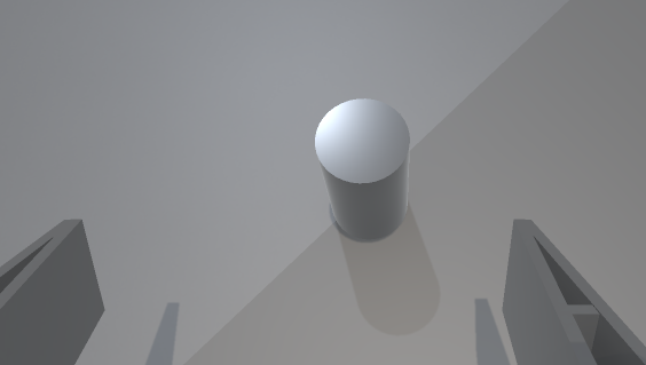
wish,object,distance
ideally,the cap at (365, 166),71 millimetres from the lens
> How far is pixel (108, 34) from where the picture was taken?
164 millimetres.
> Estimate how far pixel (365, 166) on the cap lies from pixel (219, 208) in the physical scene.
47 millimetres.
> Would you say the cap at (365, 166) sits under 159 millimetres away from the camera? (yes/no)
Yes.
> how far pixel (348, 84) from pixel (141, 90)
51 millimetres.
